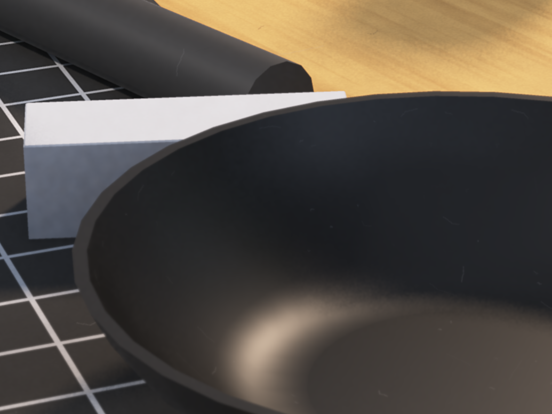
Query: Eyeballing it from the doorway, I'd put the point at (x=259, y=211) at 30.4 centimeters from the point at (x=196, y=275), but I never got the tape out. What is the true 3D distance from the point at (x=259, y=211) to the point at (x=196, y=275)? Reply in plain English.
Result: 2.8 centimeters or so.
